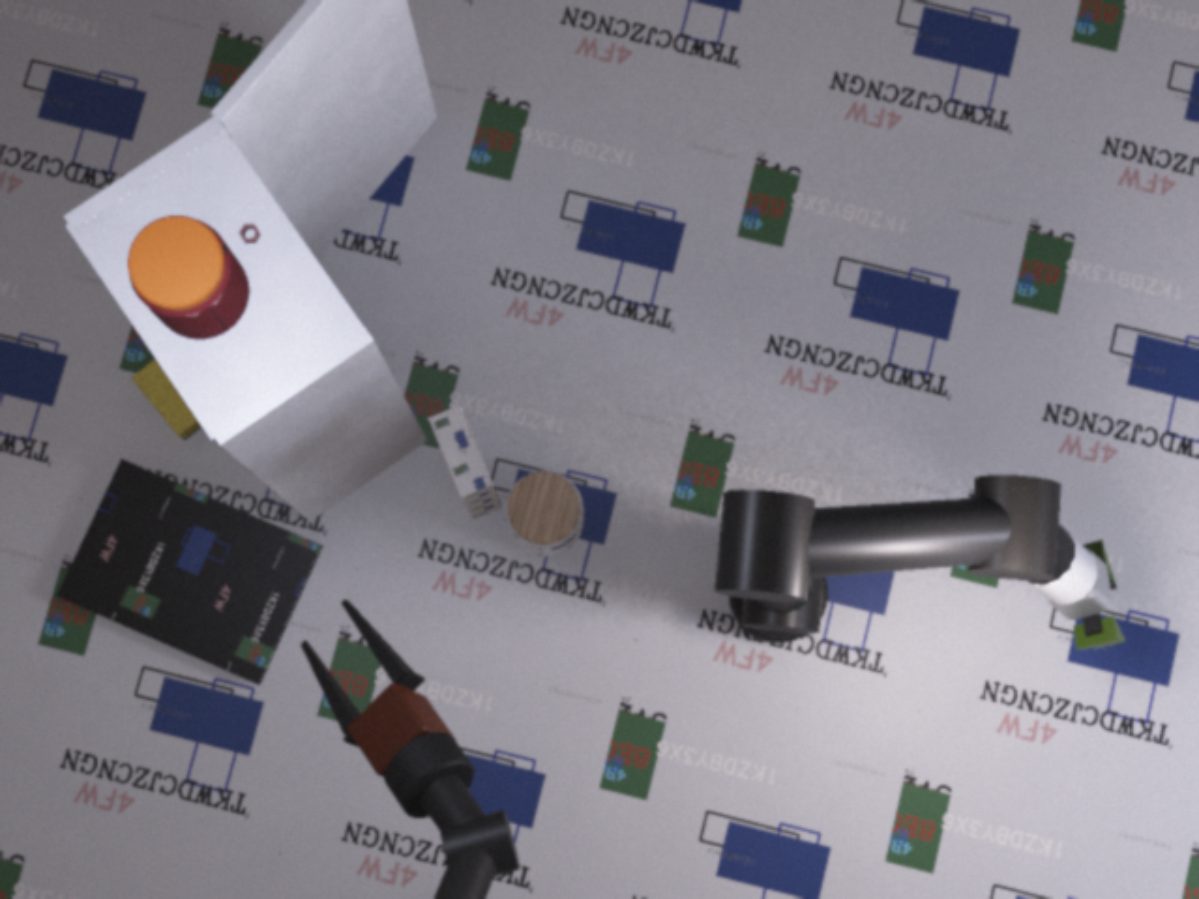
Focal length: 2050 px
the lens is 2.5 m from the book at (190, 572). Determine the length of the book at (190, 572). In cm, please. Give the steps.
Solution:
Depth = 250.0 cm (given)
Endpoints: (88, 526), (291, 615)
Apparent size = √((291 − 88)² + (615 − 526)²) = 222 px
Actual size = depth × apparent size / focal length = 250.0 × 222 / 2050 = 27.1 cm
